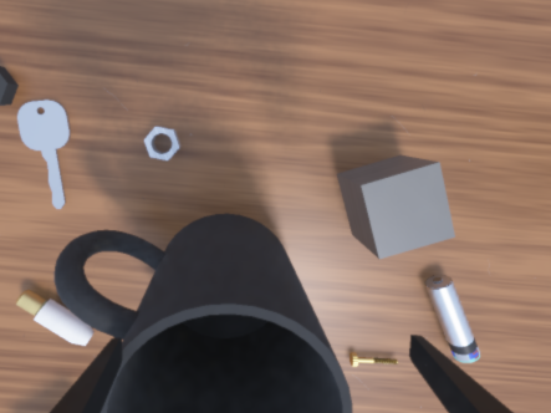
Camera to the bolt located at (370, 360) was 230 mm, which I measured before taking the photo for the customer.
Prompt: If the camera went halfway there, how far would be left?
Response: That would be 115 mm.

